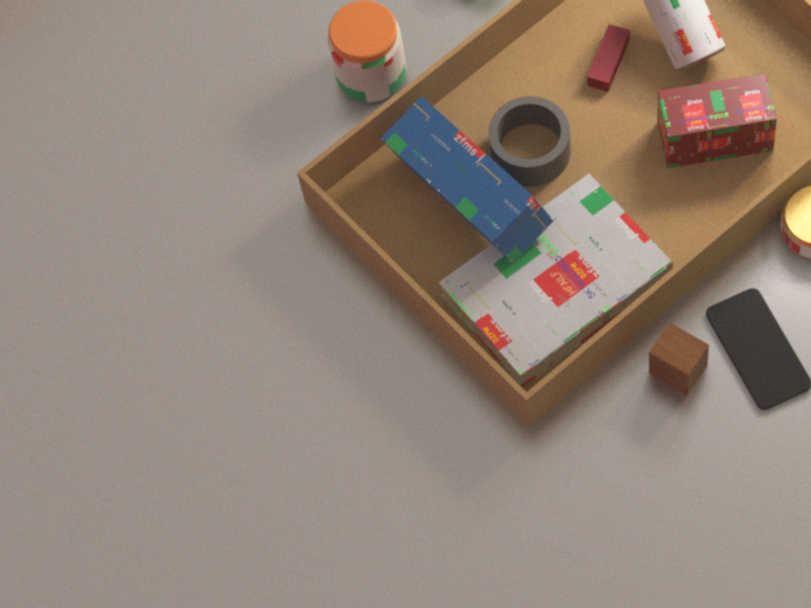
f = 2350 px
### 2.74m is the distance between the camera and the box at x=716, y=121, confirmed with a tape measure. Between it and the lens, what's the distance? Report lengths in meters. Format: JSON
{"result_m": 2.74}

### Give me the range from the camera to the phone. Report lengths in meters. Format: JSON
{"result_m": 2.69}

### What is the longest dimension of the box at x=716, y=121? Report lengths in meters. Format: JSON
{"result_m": 0.14}

